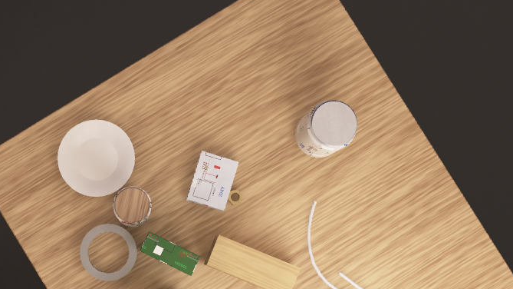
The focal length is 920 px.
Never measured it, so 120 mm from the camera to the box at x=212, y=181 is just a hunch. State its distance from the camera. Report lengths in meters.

1.69 metres.

